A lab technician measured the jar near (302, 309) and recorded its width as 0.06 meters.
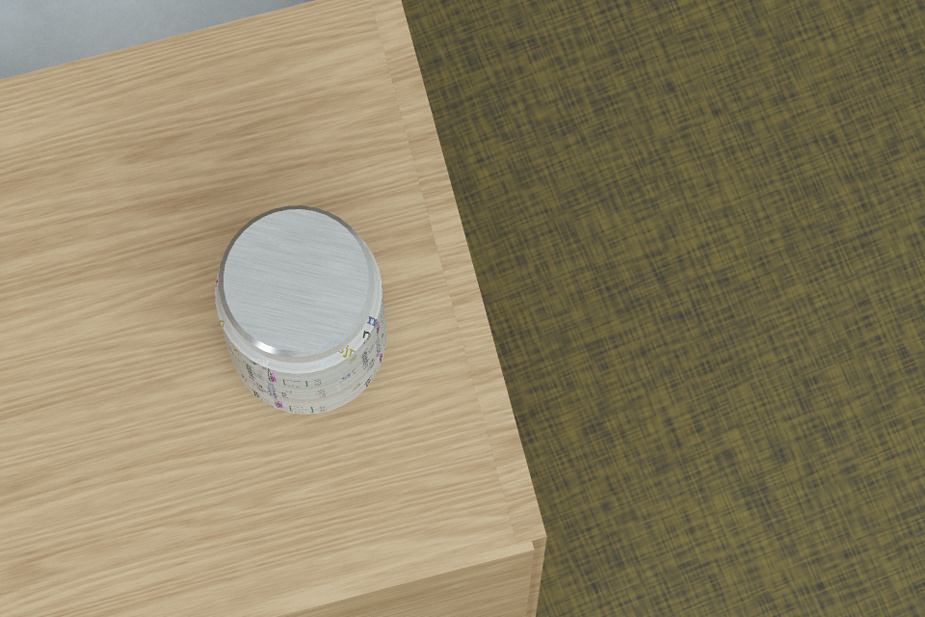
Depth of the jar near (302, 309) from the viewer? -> 1.29 meters
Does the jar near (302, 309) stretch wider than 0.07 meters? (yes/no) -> No
